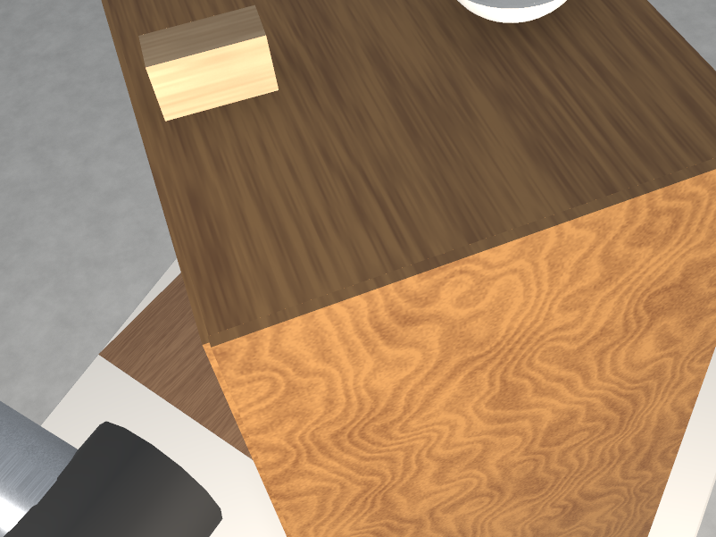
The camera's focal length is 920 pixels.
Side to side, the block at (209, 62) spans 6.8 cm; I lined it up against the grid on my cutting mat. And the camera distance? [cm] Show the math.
Real span ≈ 6.8 cm (given)
Edges: (150, 78), (268, 47)
Span in pixels = √((268 − 150)² + (78 − 47)²) = 122 px
Depth = focal length × real span / span in pixels = 920 × 6.8 / 122 = 51.3 cm
